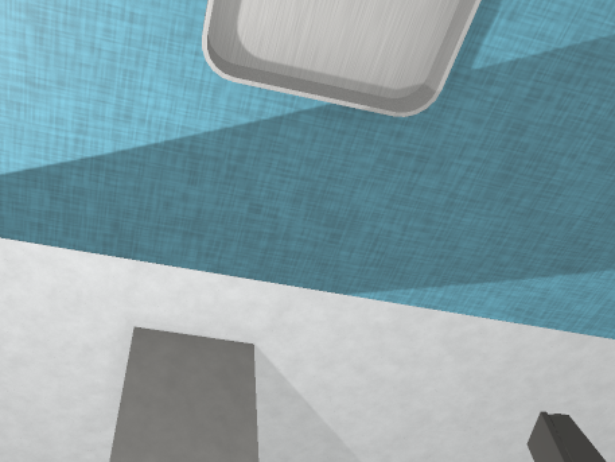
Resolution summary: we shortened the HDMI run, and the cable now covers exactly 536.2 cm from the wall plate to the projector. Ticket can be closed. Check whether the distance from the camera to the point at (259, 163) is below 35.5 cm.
No
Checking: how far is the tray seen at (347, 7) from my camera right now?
37.3 cm
